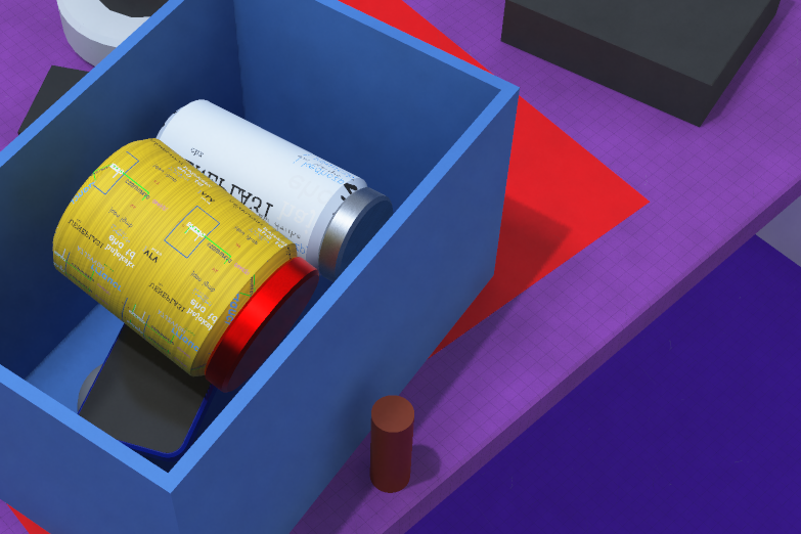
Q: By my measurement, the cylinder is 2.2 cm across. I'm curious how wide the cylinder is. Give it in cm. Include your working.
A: Physical size = 2.2 cm (given)
So the width is 2.2 cm.
